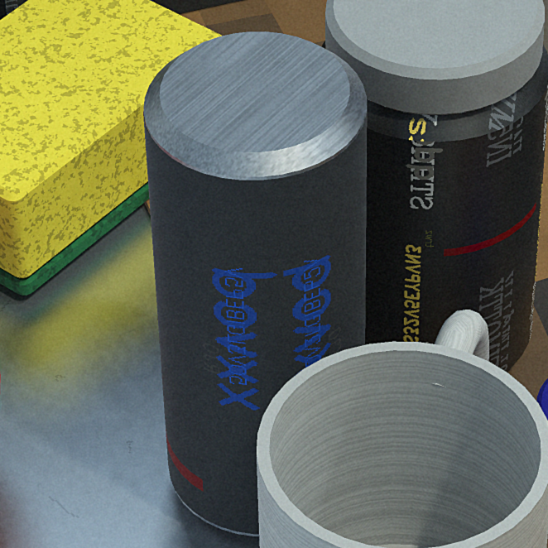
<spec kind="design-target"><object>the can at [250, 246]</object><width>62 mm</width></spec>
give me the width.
Just about 52 mm.
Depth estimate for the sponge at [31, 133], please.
Estimated at 742 mm.
